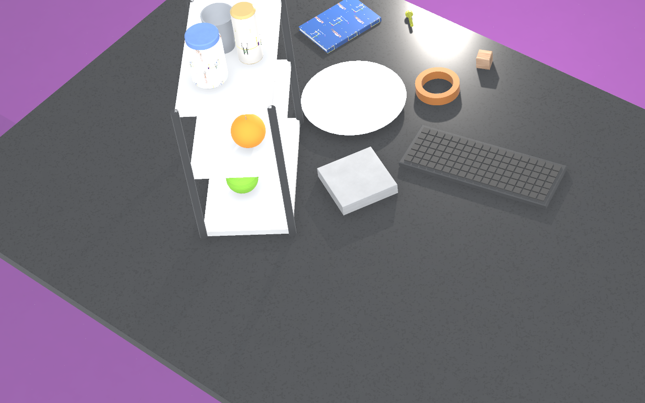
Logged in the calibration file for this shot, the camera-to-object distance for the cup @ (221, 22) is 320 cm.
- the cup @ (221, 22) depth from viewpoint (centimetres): 320
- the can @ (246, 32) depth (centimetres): 310
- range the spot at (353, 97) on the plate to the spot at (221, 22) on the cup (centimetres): 52
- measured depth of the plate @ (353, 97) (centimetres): 362
